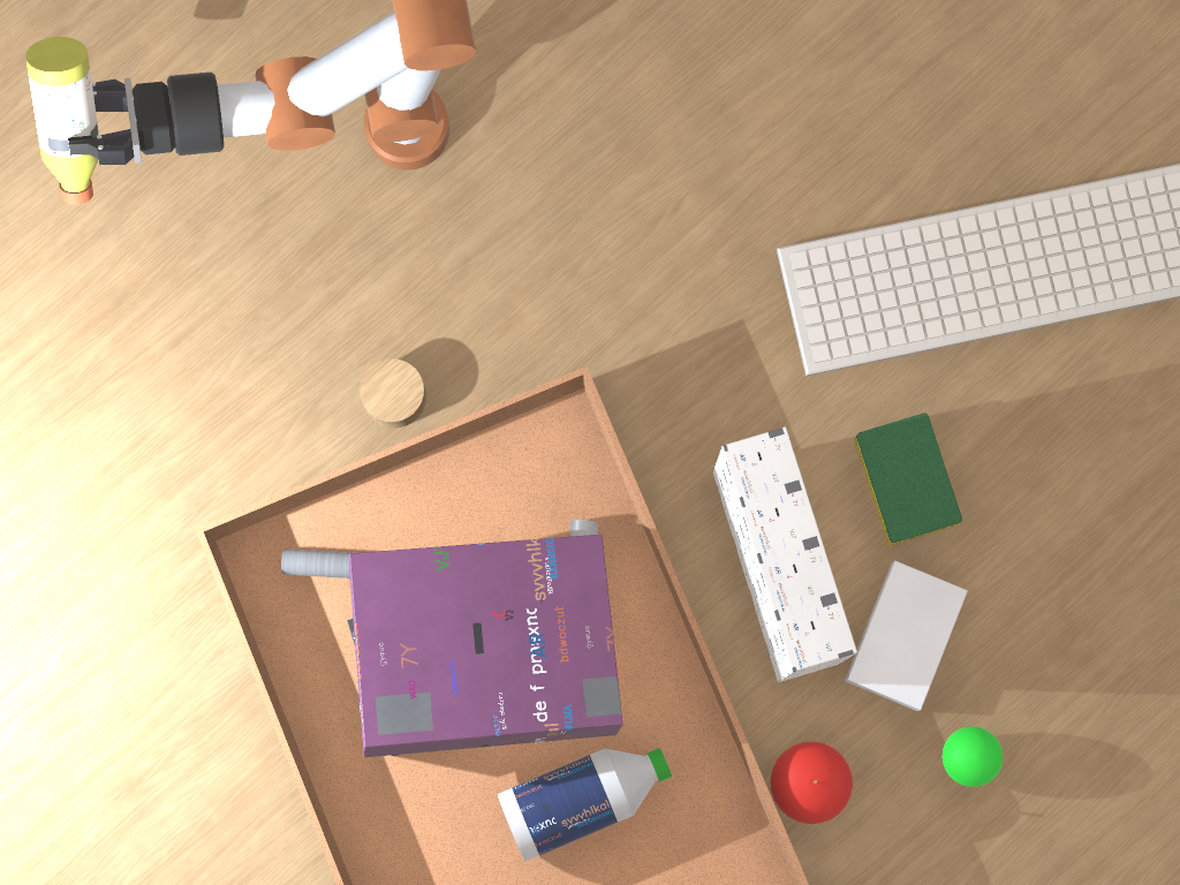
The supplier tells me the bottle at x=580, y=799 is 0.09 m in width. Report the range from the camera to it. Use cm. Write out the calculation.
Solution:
Physical size ~ 9.0 cm, as given
Edges: (574, 762), (602, 828)
Size in the image = sqrt((602 - 574)**2 + (828 - 762)**2) = 72 px
Focal length ~ 2350 px
Depth = focal length * physical size / size in the image = 2350 * 9.0 / 72 = 293.8 cm
